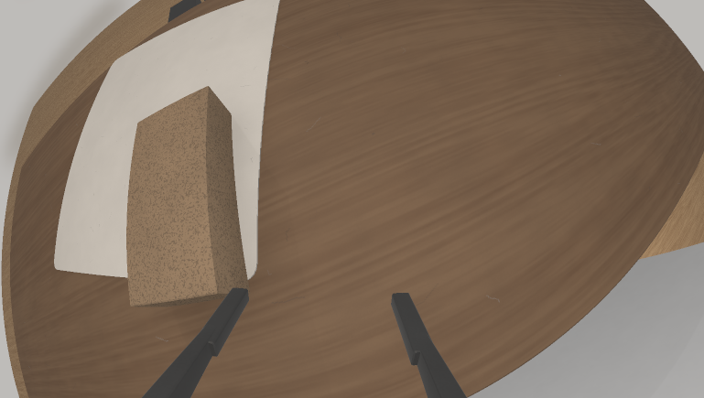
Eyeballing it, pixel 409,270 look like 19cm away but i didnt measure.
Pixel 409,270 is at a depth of 14.9cm.
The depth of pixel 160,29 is 27.7cm.
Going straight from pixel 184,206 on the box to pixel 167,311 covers 8.8cm.
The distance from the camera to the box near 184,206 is 13.1cm.
